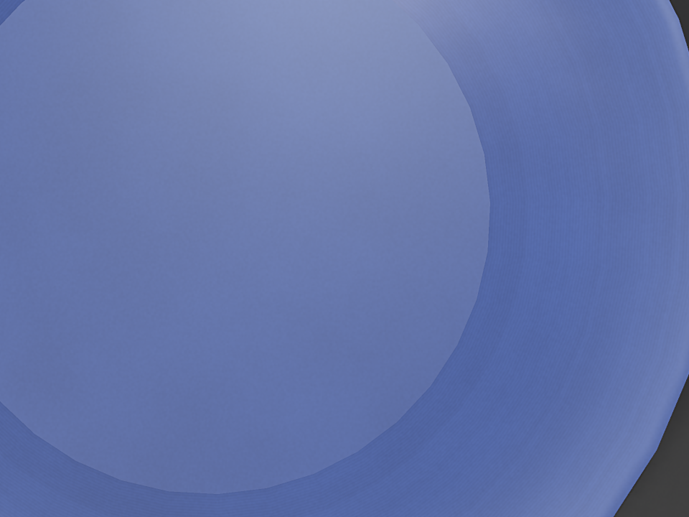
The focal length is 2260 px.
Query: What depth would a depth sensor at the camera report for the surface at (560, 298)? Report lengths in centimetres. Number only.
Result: 46.3
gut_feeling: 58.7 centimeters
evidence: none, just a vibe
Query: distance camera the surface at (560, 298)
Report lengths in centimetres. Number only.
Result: 46.3
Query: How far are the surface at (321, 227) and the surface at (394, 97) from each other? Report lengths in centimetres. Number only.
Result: 3.1
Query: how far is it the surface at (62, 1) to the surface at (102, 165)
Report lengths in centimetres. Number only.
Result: 3.5
